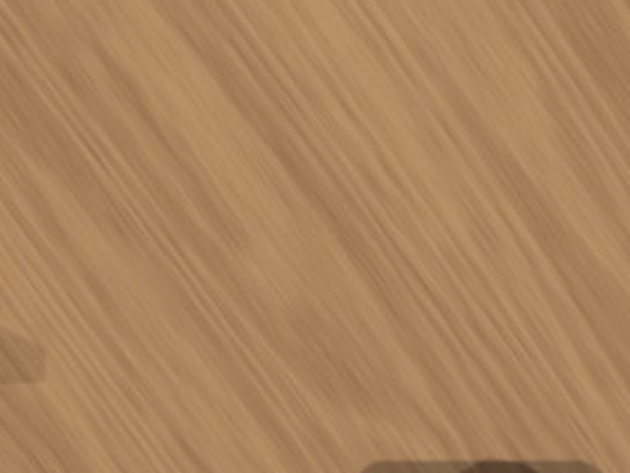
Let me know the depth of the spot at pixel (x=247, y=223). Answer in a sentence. Seen from the camera, the spot at pixel (x=247, y=223) lies at a depth of 243 mm.
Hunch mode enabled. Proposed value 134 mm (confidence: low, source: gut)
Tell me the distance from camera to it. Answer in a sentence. The distance from the camera to the spot at pixel (x=247, y=223) is 243 mm.
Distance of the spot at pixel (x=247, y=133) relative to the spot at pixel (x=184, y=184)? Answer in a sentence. As the crow flies, the spot at pixel (x=184, y=184) to the spot at pixel (x=247, y=133) is 19 mm.
